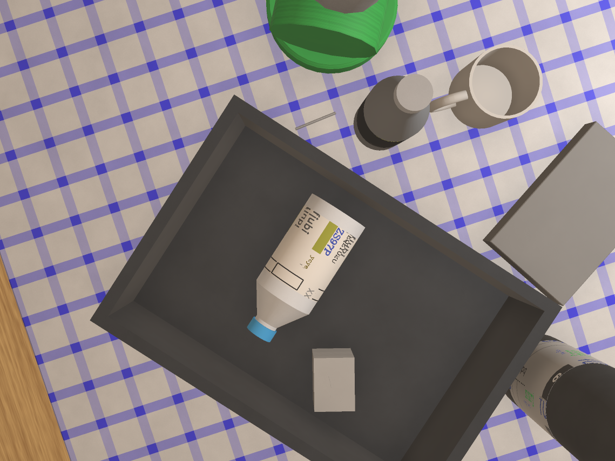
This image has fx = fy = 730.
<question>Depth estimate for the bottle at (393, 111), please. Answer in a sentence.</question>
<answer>The bottle at (393, 111) sits 637 millimeters from the camera.</answer>
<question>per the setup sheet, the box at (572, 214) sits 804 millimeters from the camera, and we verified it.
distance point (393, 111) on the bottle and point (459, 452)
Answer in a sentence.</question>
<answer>The Euclidean distance from point (393, 111) on the bottle to point (459, 452) measures 339 millimeters.</answer>
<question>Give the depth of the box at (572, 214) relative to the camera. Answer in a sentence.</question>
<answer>Along the camera's viewing axis, the box at (572, 214) is 804 millimeters out.</answer>
